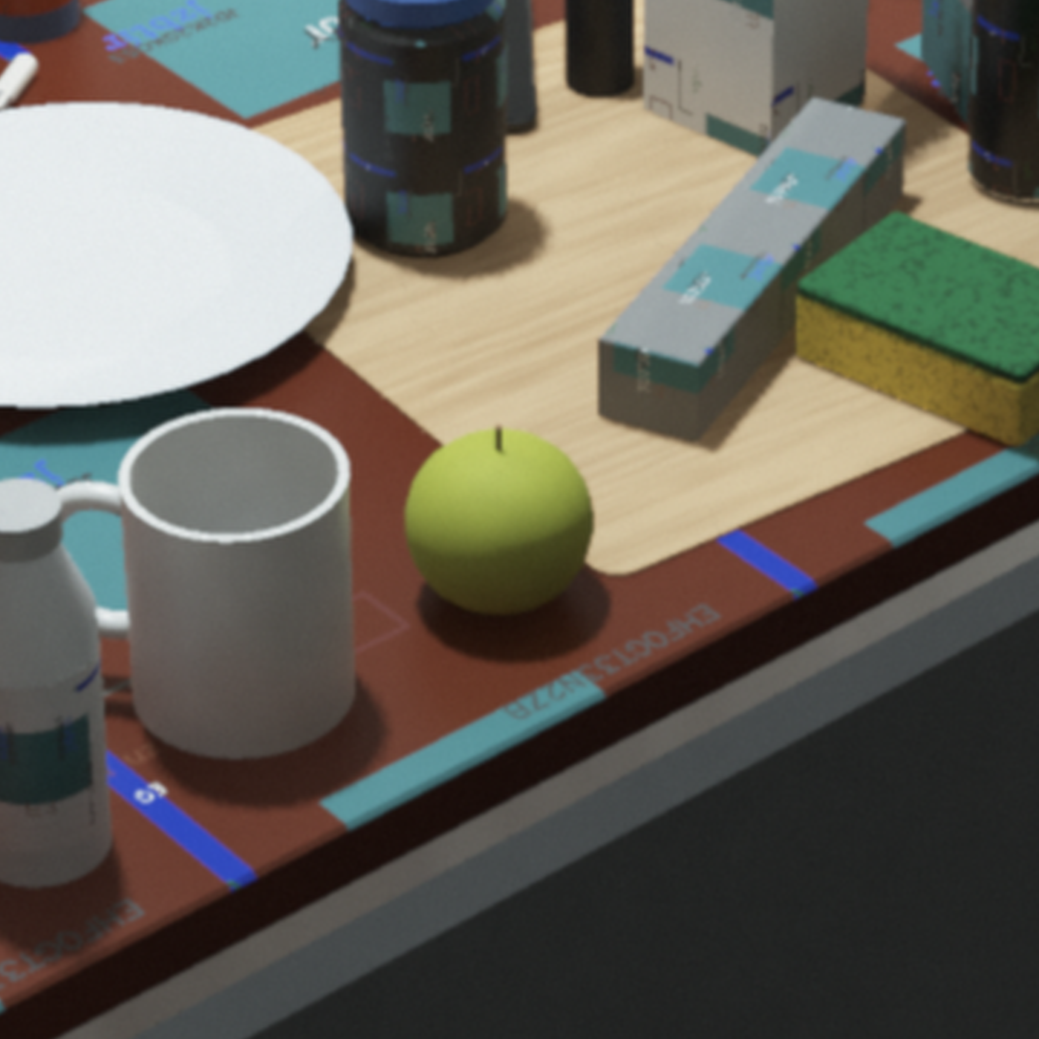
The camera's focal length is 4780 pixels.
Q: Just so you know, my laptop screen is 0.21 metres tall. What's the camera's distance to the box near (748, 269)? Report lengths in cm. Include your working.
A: Physical span ≈ 5.1 cm
Endpoints: (700, 225), (796, 305)
Apparent span = √((796 − 700)² + (305 − 225)²) = 125 px
Distance = focal length × physical span / apparent span = 4780 × 5.1 / 125 = 195.0 cm
